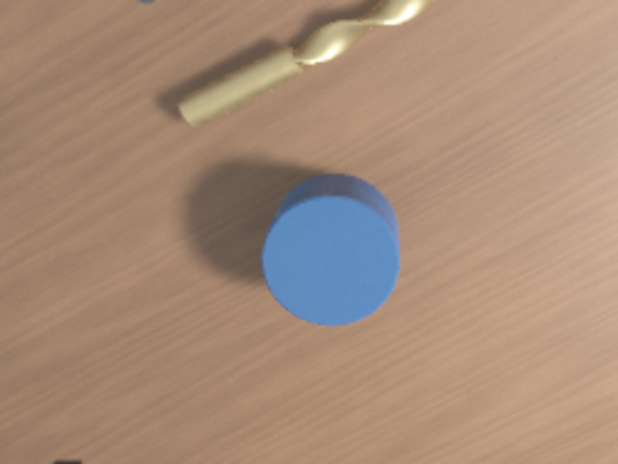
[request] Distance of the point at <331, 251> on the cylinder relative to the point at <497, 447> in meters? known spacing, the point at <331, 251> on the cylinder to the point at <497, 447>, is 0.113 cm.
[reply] 0.113 cm can't be right. It looks like about 0.113 meters.
